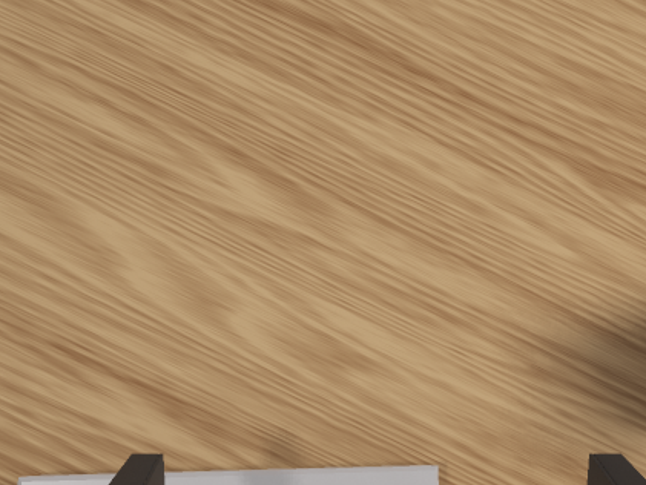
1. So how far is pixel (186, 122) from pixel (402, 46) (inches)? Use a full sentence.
The Euclidean distance from pixel (186, 122) to pixel (402, 46) measures 3 inches.
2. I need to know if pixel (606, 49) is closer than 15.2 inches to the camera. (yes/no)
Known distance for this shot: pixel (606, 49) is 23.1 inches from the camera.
no
